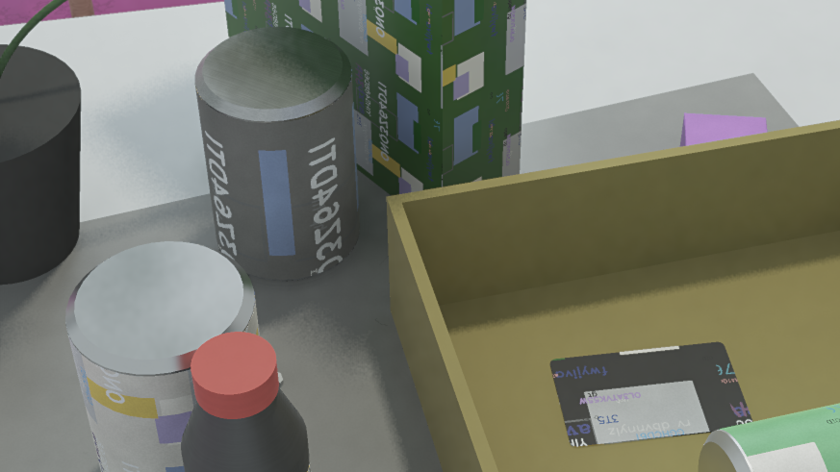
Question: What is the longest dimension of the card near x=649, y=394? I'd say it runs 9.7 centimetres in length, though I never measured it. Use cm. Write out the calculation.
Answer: Distance from the camera ≈ 70.2 cm
Opposite edges: (560, 403), (738, 383)
Size in pixels = sqrt((738 - 560)^2 + (403 - 383)^2) = 179 px
Focal length ≈ 1500 px
True size = distance from the camera * size in pixels / focal length = 70.2 * 179 / 1500 = 8.4 cm
